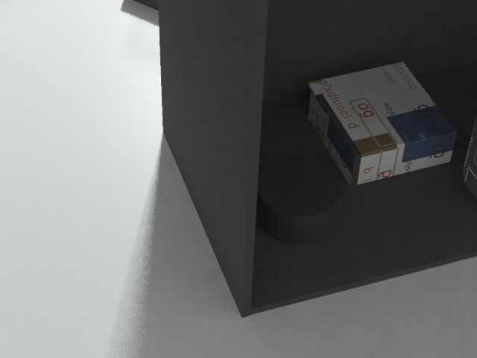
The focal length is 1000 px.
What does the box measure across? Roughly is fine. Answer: 8 cm
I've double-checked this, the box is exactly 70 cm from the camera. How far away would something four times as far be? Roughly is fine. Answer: 280 cm
